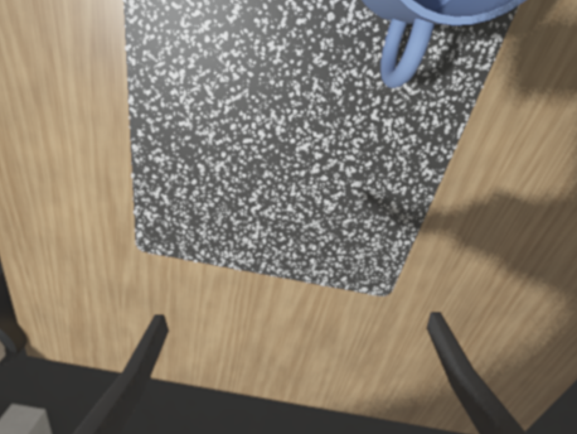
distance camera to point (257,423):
1823 millimetres
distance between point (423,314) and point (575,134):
228 millimetres
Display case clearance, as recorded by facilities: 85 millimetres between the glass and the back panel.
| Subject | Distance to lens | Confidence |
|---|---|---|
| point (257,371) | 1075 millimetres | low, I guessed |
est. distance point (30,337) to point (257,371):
297 millimetres
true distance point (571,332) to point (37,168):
594 millimetres
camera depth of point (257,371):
460 millimetres
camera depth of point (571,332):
385 millimetres
